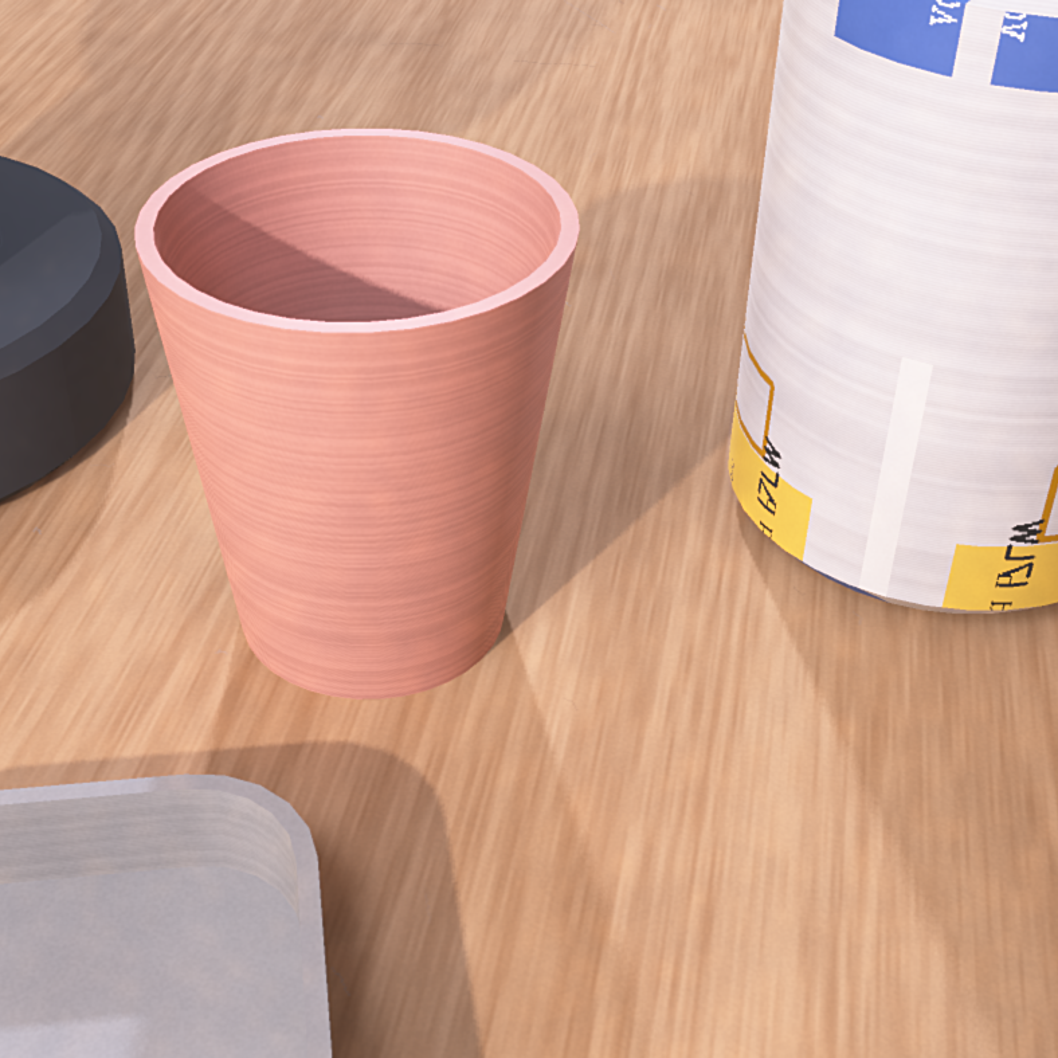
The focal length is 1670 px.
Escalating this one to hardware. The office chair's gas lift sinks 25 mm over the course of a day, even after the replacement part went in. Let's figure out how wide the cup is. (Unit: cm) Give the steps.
Distance from the camera: about 27.8 cm
Opposite edges: (195, 456), (553, 356)
Span in the image = sqrt((553 - 195)^2 + (456 - 356)^2) = 372 px
True span = distance from the camera * span in the image / focal length = 27.8 * 372 / 1670 = 6.2 cm
